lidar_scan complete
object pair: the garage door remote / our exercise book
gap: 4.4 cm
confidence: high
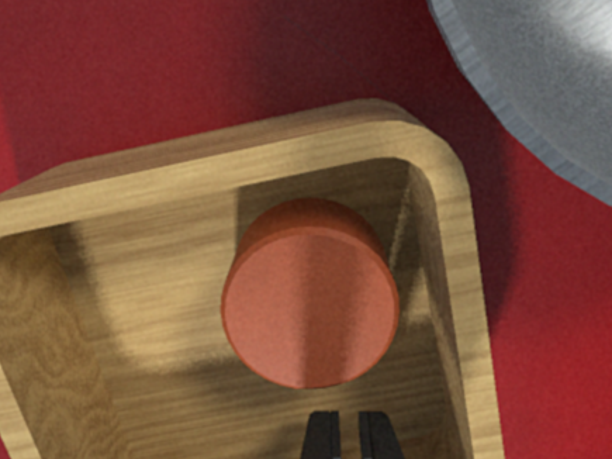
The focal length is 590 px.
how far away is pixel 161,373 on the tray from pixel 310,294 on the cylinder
6.5 cm

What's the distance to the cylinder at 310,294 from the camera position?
13.5 cm

